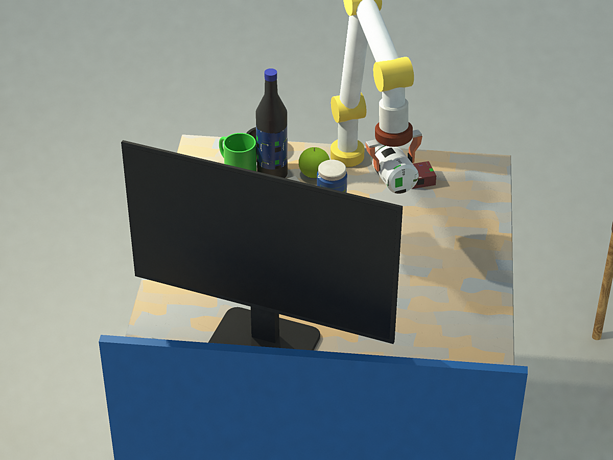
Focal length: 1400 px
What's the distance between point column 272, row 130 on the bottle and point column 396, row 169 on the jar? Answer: approximately 0.38 m
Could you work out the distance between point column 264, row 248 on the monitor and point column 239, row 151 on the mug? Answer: approximately 0.69 m
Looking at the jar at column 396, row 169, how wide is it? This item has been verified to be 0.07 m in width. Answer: 0.07 m
